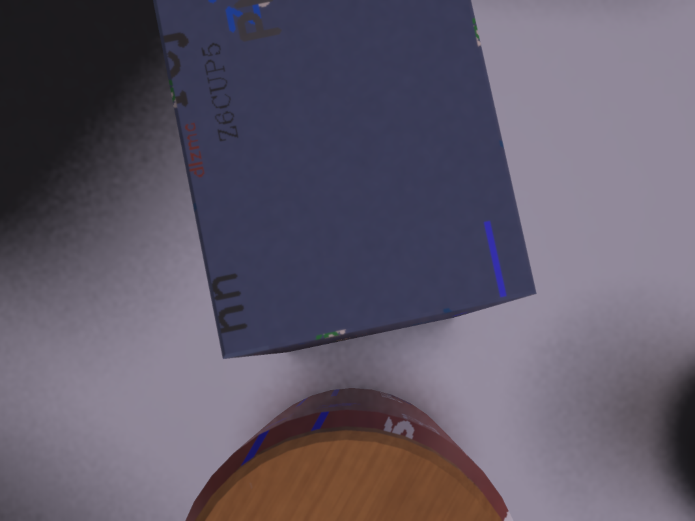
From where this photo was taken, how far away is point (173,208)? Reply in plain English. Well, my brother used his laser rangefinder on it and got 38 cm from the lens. 38 cm.
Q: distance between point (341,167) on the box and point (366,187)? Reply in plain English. 0.7 cm
